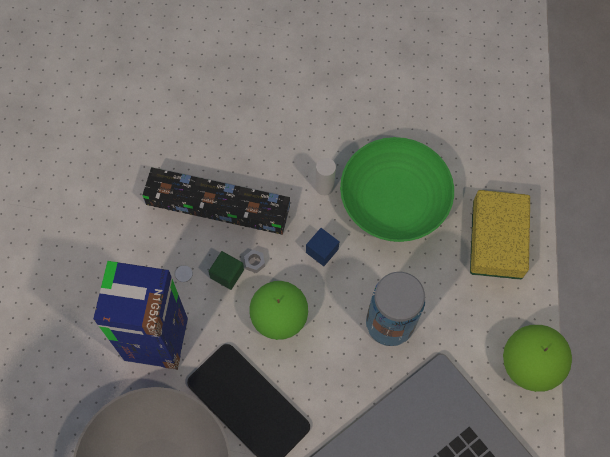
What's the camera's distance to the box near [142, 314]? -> 102.4 cm
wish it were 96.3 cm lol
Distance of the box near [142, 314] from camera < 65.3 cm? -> no
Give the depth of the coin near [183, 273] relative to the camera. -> 125.4 cm
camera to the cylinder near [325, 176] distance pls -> 124.1 cm
